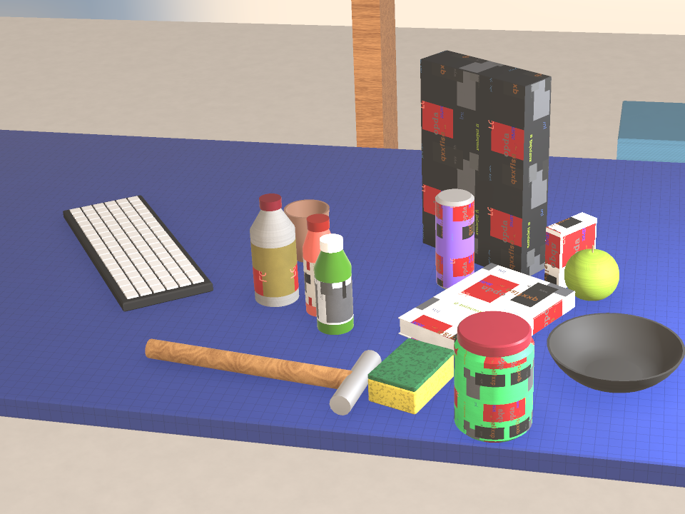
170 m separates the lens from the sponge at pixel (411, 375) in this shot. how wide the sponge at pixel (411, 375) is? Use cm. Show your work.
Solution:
170 m can't be right, so I'll go by the picture.
Distance from the camera ~ 153.5 cm
Edge pixels: (390, 354), (432, 396)
Apparent span = sqrt((432 - 390)**2 + (396 - 354)**2) = 59 px
Focal length ~ 1280 px
Actual span = distance from the camera * apparent span / focal length = 153.5 * 59 / 1280 = 7.1 cm
